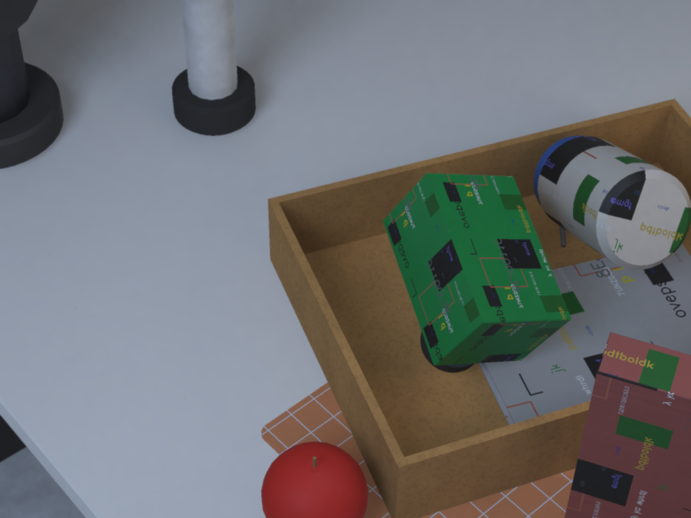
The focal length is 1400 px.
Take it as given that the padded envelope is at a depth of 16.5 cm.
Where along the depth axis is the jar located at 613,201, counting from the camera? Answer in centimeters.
113.5

